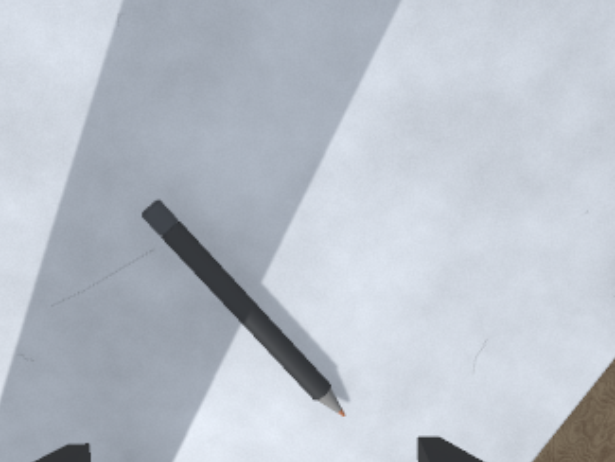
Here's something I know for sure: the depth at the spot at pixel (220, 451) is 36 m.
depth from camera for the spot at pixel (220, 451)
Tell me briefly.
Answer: That 36 m doesn't fit this picture. I'd estimate 36 centimetres.
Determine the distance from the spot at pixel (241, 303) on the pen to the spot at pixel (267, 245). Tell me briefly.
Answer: 2.7 centimetres
